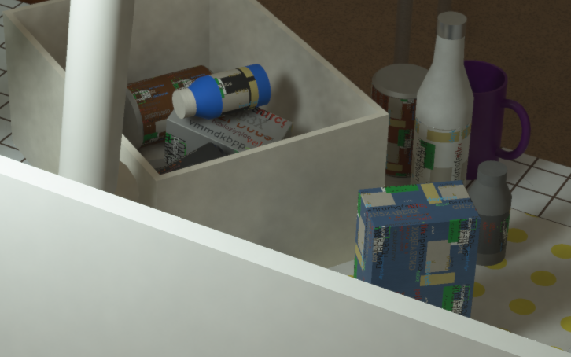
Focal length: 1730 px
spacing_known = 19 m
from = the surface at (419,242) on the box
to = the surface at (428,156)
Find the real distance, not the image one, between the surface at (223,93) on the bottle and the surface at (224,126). roughly 0.05 m
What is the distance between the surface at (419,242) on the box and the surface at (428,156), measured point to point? About 0.26 m, going by the photo. Is 19 m a typo?
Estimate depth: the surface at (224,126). roughly 1.84 m
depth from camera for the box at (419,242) roughly 1.6 m
